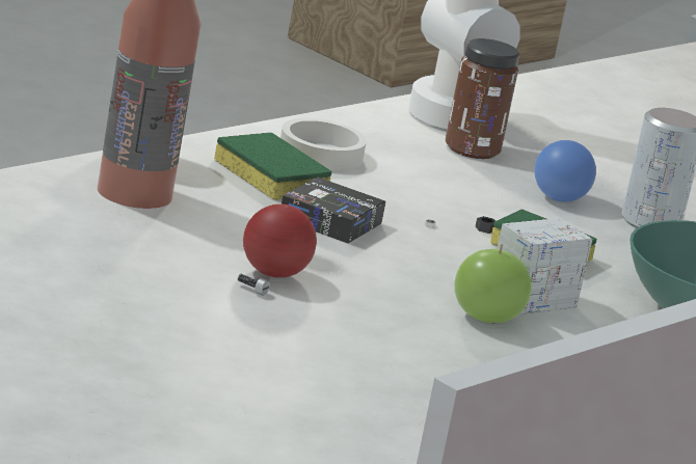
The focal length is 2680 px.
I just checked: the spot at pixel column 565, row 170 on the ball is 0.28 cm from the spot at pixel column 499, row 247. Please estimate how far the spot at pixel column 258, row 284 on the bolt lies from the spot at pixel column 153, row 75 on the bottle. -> 0.25m
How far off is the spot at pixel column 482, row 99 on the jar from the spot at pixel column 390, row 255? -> 0.34m
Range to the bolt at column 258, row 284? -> 2.5m
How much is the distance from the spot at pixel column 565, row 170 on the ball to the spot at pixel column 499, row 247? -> It looks closer to 0.28m, so I'd double-check that 0.28 cm.
